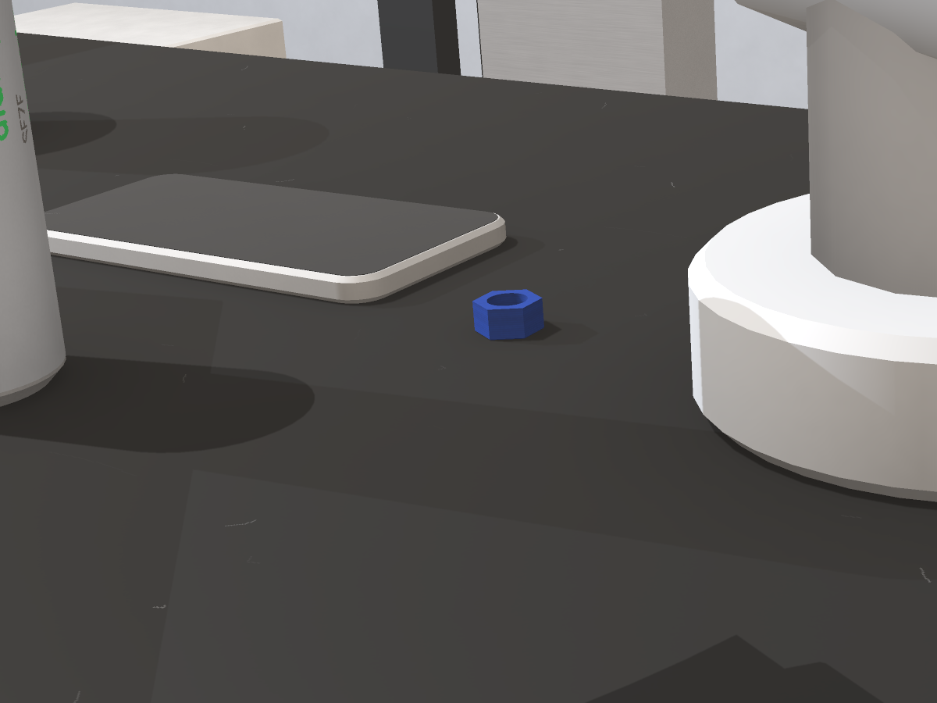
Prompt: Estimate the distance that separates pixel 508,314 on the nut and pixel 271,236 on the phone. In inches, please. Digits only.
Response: 4.5

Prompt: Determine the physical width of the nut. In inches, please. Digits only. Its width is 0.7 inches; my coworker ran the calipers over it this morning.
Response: 0.7

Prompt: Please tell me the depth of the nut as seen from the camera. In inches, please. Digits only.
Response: 19.6

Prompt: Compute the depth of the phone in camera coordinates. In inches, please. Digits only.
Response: 23

